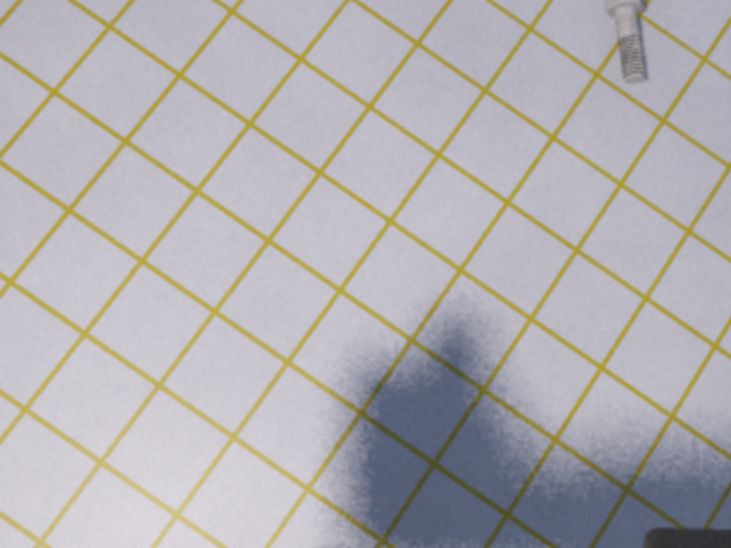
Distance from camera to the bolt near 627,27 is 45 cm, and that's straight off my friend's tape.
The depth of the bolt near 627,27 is 45 cm.
